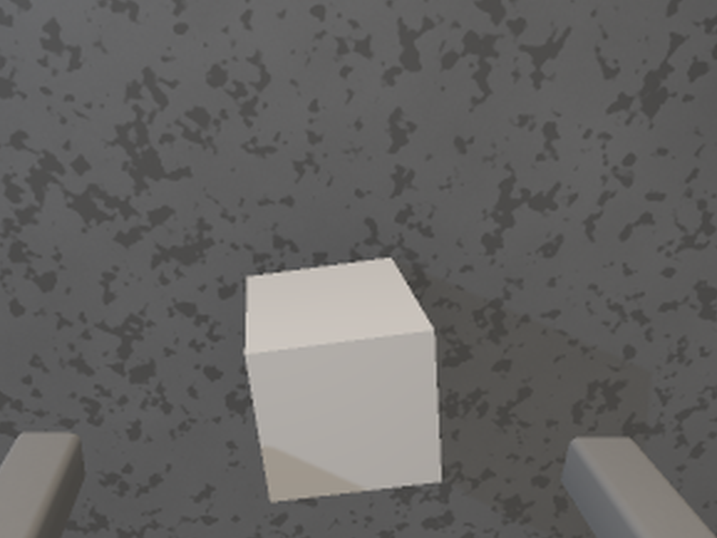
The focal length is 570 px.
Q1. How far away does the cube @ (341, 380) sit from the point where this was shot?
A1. ~4.7 inches

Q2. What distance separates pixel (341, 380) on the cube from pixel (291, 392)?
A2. ~0.4 inches

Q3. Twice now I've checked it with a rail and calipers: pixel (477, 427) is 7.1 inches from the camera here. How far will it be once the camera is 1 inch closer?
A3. 6.1 inches

